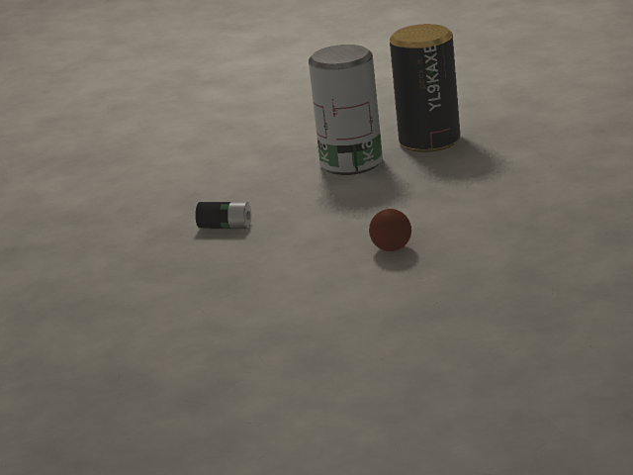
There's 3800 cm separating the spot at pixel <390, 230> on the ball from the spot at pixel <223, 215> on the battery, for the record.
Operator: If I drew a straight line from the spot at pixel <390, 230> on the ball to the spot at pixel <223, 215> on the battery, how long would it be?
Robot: That 3800 cm doesn't fit this picture. I'd estimate 19 cm.
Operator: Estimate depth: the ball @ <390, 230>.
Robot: about 162 cm
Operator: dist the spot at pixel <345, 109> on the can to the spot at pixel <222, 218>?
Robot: about 18 cm
